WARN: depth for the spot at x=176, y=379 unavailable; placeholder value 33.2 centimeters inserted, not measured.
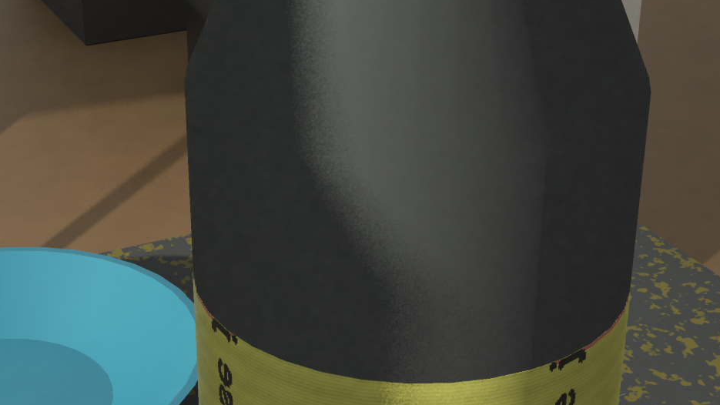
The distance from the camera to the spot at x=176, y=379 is 45.1 centimeters.
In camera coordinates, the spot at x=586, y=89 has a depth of 20.8 centimeters.
